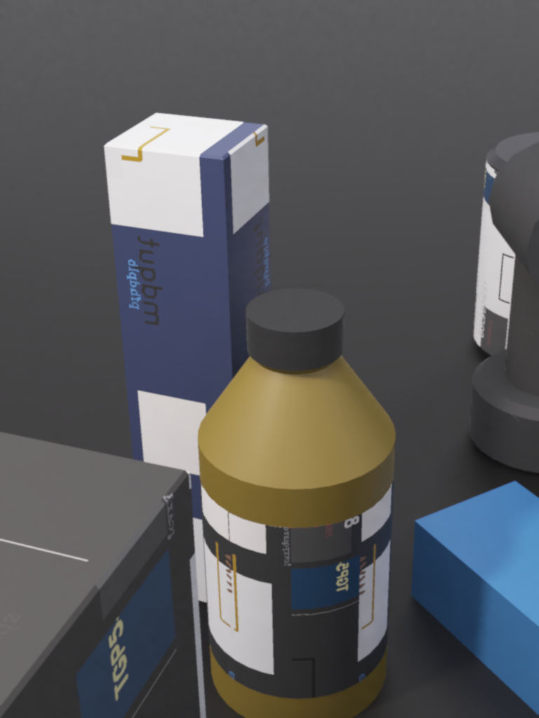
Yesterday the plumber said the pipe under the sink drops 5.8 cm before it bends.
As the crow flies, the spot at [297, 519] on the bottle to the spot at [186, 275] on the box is 9 cm.
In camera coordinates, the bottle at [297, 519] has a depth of 34.6 cm.
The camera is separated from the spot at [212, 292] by 37.8 cm.
